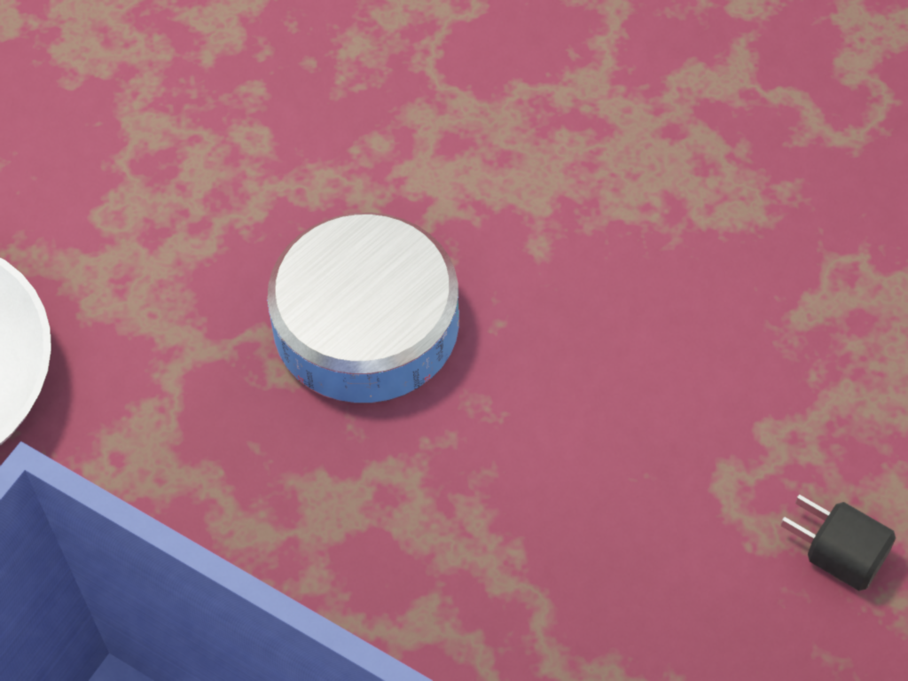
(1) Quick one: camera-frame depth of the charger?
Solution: about 77.5 cm
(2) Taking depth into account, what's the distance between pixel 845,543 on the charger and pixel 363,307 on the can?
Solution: about 23 cm
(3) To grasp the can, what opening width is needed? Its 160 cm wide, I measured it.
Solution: About 8.3 cm, going by the photo. Is 160 cm a typo?
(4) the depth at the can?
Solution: about 82.3 cm
